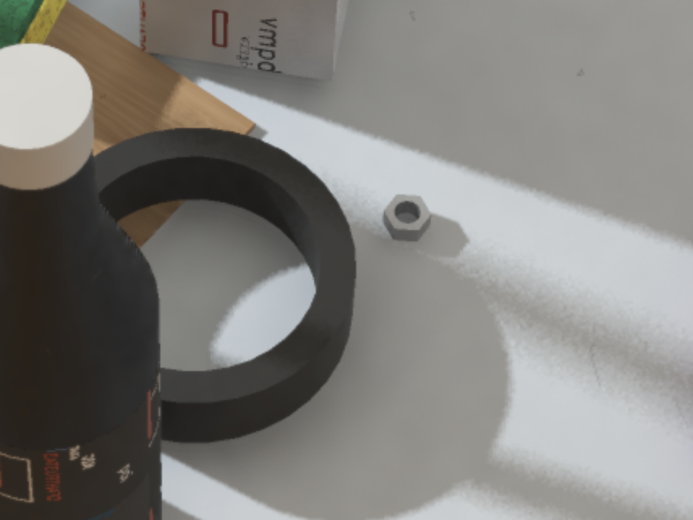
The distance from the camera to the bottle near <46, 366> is 801 mm.
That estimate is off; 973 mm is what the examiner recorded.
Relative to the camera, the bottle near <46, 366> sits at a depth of 973 mm.
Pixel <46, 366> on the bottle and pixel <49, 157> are 93 mm apart.
